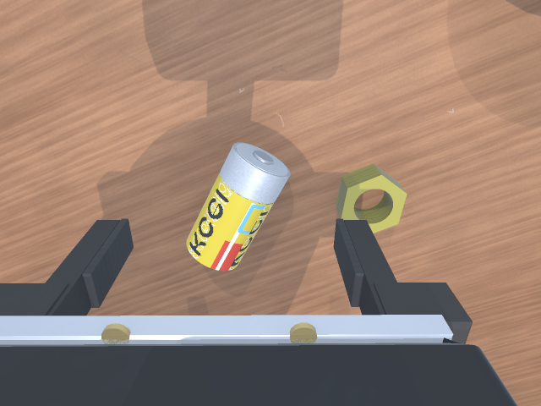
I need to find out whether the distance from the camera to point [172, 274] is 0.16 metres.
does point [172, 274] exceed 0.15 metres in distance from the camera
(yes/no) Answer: yes
